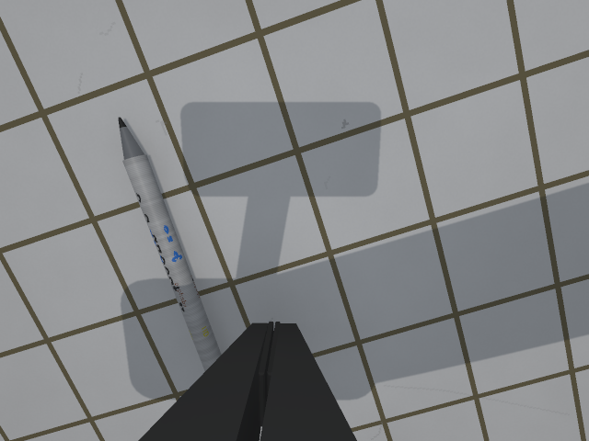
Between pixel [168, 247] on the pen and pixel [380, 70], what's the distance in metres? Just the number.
0.099
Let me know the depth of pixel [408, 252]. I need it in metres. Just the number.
0.129
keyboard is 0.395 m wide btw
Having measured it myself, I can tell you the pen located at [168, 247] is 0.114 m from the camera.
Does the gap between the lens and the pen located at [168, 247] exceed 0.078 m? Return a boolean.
true
